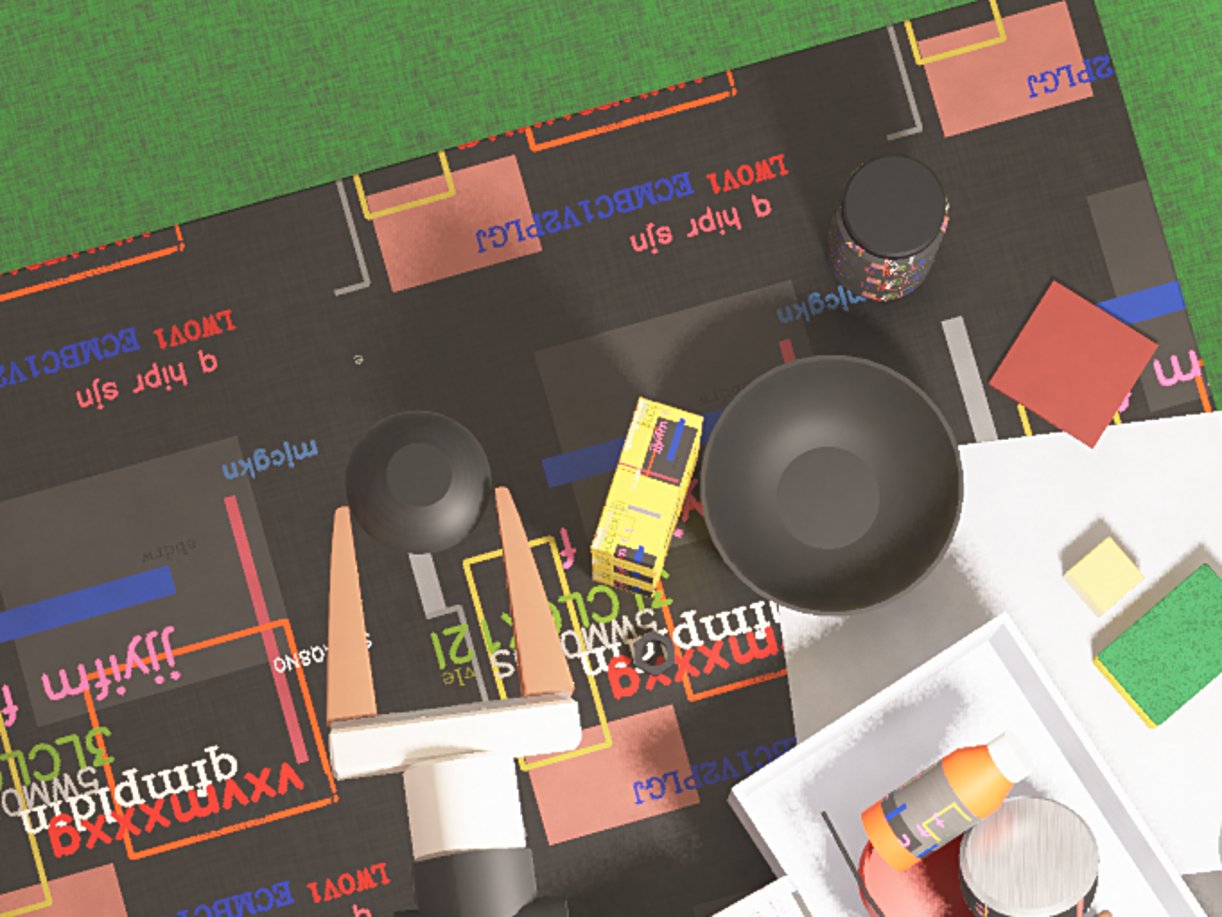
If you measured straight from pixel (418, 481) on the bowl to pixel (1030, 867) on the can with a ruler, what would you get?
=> 0.47m
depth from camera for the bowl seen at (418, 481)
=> 2.4m
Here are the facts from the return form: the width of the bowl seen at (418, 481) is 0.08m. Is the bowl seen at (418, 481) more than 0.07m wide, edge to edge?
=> yes
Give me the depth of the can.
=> 2.57m
